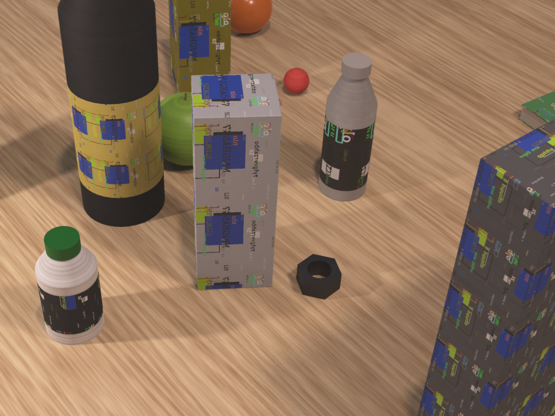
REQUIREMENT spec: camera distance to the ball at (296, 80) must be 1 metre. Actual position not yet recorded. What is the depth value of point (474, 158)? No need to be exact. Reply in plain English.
Close to 1.05 metres.
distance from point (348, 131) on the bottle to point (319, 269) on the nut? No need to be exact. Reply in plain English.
~0.15 metres
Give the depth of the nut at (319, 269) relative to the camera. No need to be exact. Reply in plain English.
0.89 metres.
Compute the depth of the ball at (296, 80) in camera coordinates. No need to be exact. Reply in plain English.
1.11 metres or so.
